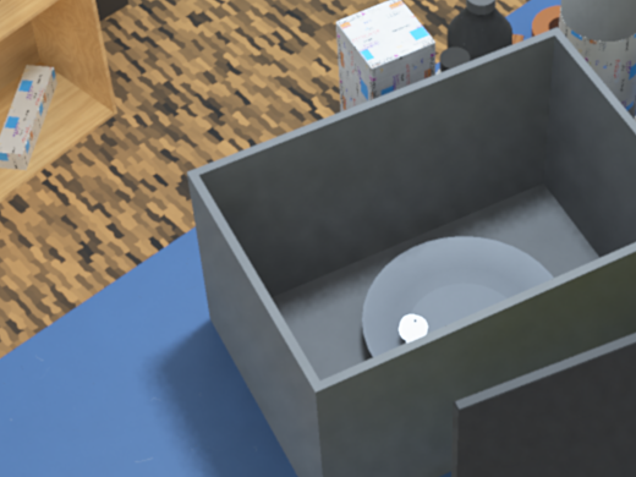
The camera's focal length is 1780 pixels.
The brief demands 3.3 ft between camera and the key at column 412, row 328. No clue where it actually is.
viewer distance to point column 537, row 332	5 ft
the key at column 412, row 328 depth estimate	5.5 ft
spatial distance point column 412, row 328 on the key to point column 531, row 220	0.6 ft
